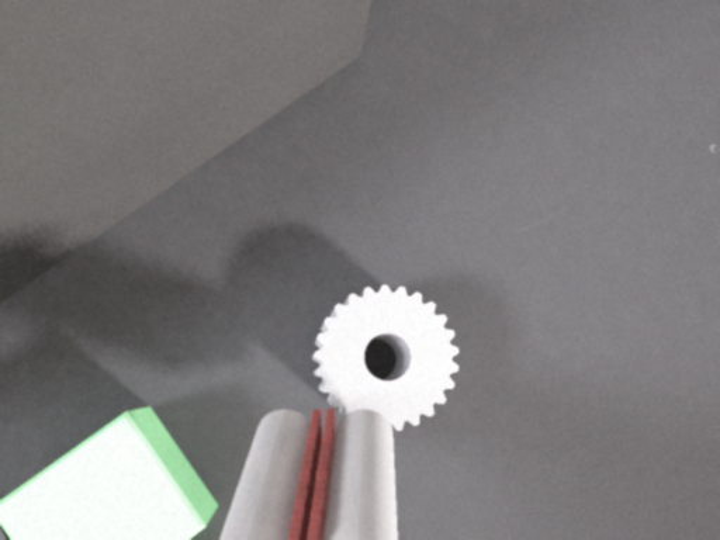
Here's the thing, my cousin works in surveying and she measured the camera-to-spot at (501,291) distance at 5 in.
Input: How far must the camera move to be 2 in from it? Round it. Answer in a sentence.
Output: That would be 3 in.
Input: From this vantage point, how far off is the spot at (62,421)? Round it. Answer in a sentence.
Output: The camera depth at the spot at (62,421) is 5 in.
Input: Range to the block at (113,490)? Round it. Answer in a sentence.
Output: The distance from the camera to the block at (113,490) is 4 in.
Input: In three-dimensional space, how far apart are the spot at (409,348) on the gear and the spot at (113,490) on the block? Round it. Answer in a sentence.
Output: As the crow flies, the spot at (409,348) on the gear to the spot at (113,490) on the block is 2 in.
